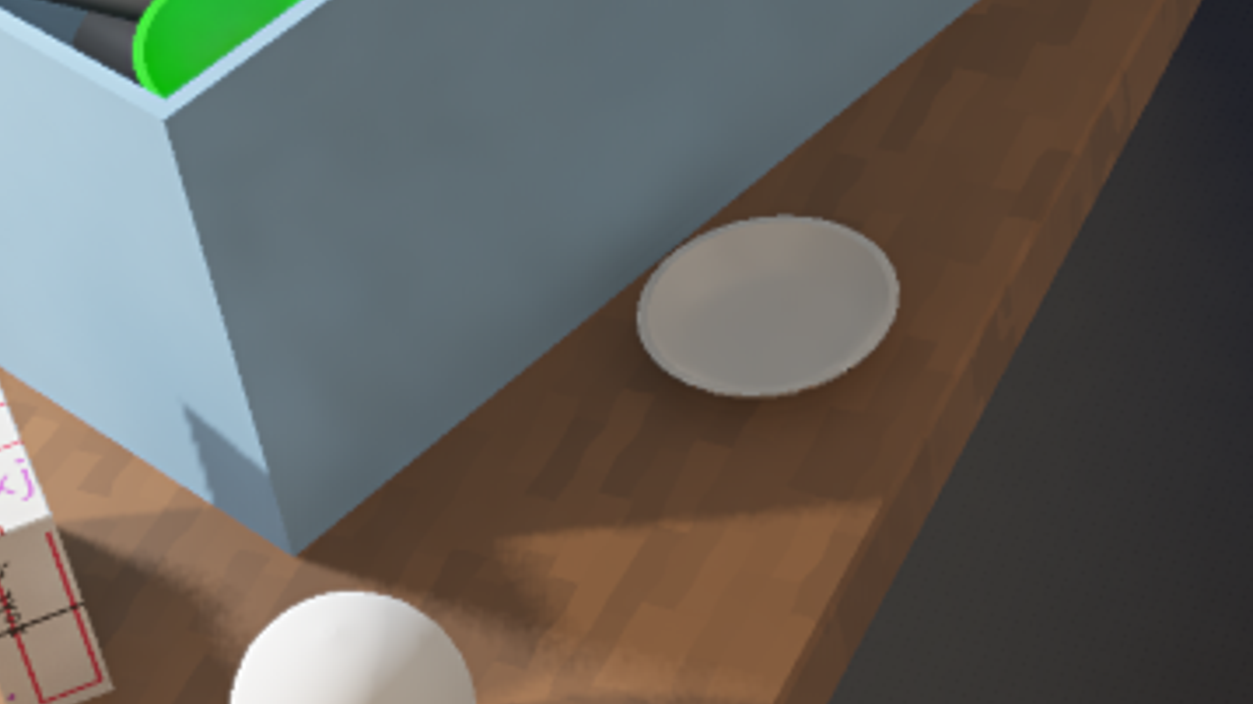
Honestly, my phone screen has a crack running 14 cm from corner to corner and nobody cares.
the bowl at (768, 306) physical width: 7.7 cm
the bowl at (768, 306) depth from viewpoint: 118.2 cm
